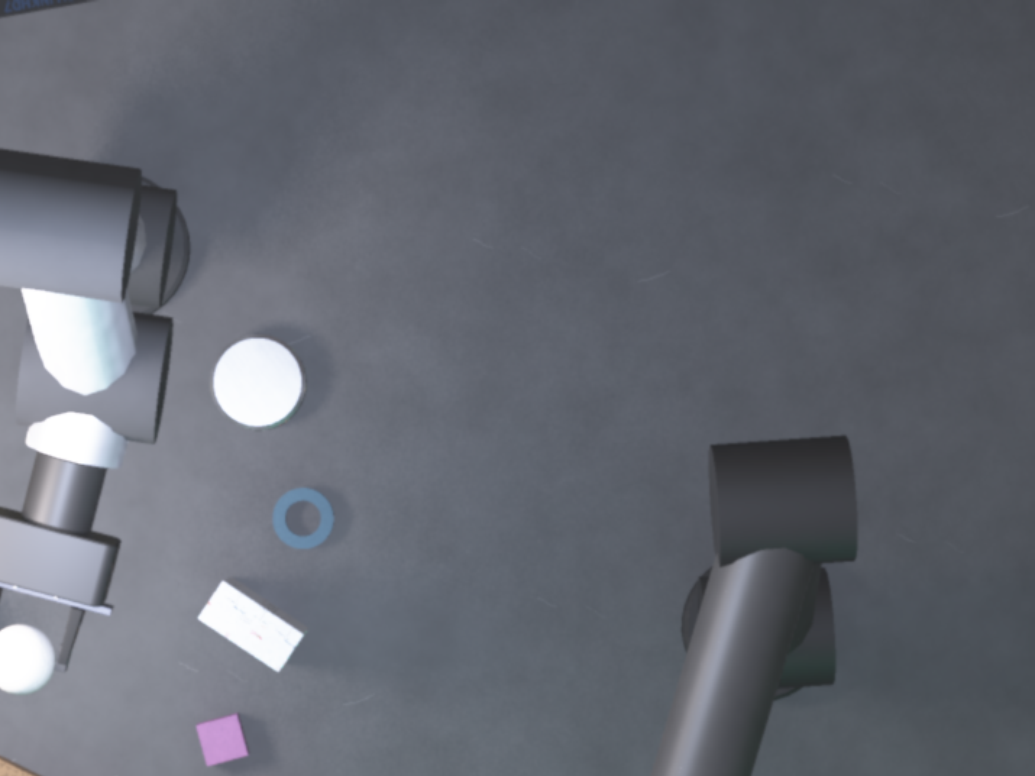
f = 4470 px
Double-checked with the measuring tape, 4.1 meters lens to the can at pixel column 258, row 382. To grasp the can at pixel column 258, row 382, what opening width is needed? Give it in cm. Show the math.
Depth ≈ 410.0 cm (as stated)
Edge pixels: (210, 382), (306, 382)
Apparent size = 306 - 210 = 96 px
Physical size = depth × apparent size / focal length = 410.0 × 96 / 4470 = 8.8 cm
